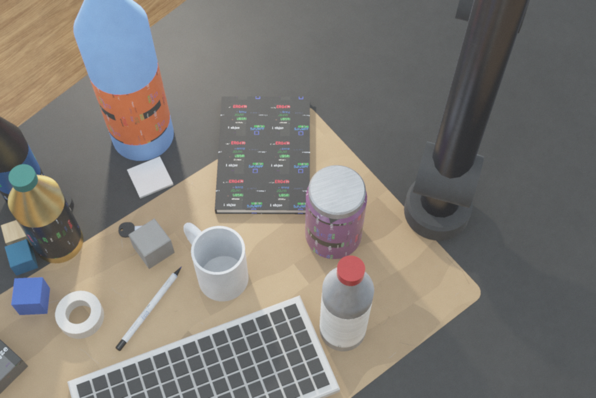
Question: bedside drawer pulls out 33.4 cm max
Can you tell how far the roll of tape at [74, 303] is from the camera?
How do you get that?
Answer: Real size ≈ 5.6 cm
Edge pixels: (60, 327), (99, 301)
Apparent size = √((99 - 60)² + (327 - 301)²) = 47 px
Focal length ≈ 820 px
Distance from the camera = focal length × real size / apparent size = 820 × 5.6 / 47 = 97.7 cm
